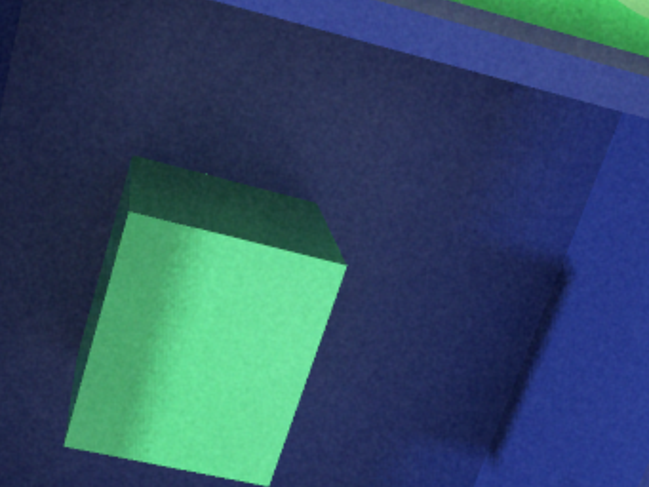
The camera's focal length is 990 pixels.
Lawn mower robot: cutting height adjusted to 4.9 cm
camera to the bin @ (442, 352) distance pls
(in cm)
The bin @ (442, 352) sits 22.5 centimetres from the camera.
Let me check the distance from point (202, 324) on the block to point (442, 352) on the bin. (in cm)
In the real scene, point (202, 324) on the block and point (442, 352) on the bin are separated by 7 centimetres, point to point.
